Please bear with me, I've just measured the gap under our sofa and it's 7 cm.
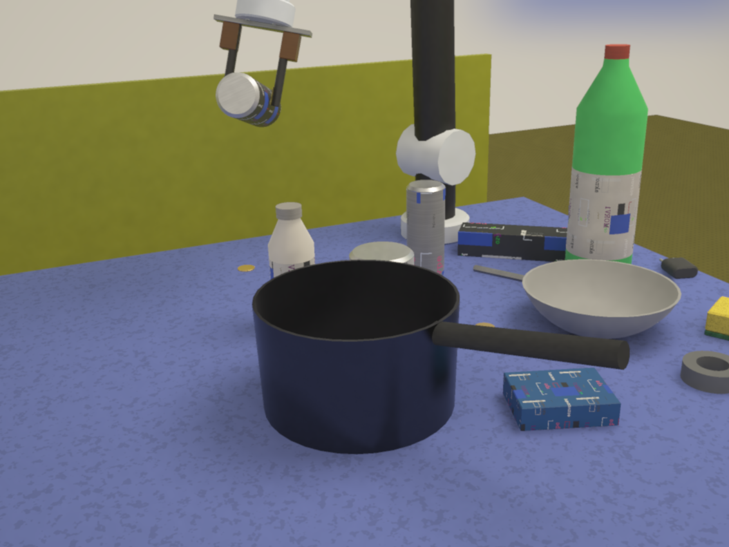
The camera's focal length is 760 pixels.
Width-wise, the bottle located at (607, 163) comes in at 8.6 cm.
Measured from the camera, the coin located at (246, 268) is 113.8 cm away.
